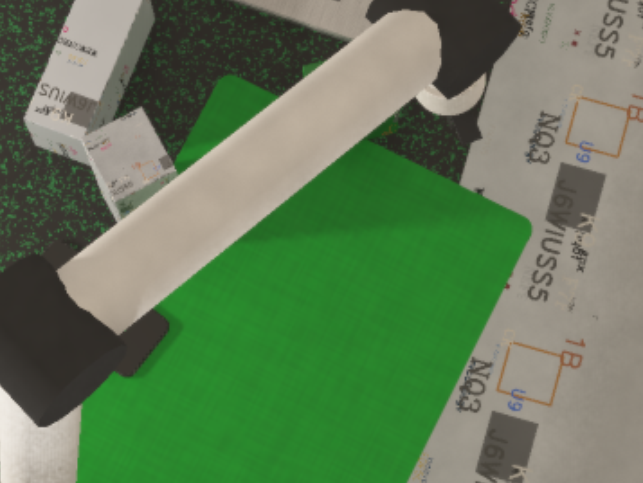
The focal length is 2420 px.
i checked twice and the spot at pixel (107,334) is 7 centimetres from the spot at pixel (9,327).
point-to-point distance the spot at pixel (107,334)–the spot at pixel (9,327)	7 centimetres
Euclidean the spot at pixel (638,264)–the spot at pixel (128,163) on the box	116 centimetres
